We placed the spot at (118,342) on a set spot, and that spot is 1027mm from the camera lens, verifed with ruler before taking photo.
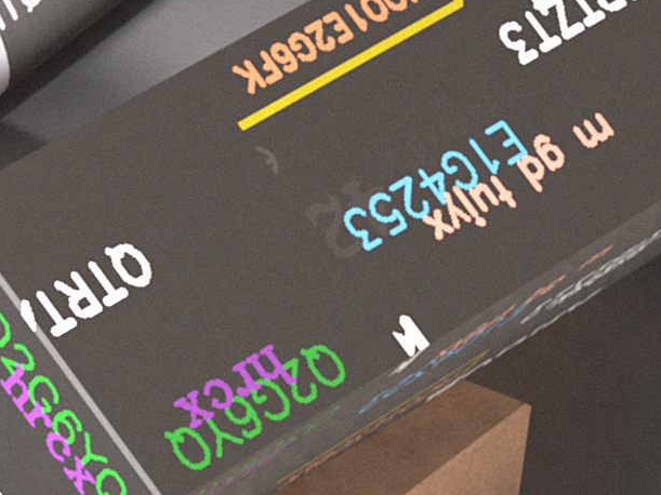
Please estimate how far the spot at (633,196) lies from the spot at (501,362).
162mm.
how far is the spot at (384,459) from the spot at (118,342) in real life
129mm.
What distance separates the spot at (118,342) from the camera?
1027mm.
